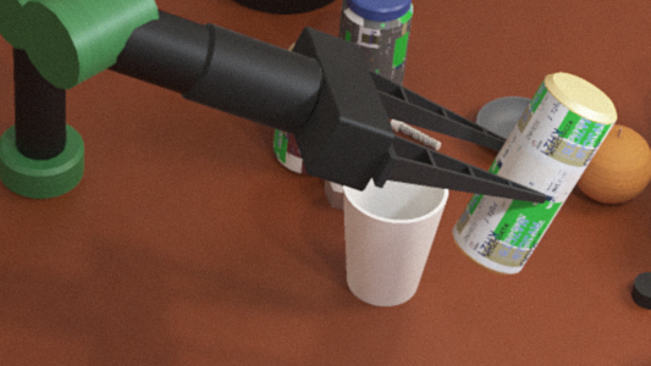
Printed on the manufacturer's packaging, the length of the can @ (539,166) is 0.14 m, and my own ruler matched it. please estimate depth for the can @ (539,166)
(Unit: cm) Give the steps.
Physical size = 14.0 cm (given)
Edges: (478, 265), (589, 83)
Size in the image = √((589 - 478)² + (265 - 83)²) = 213 px
Focal length ≈ 2140 px
Depth = focal length × physical size / size in the image = 2140 × 14.0 / 213 = 140.7 cm
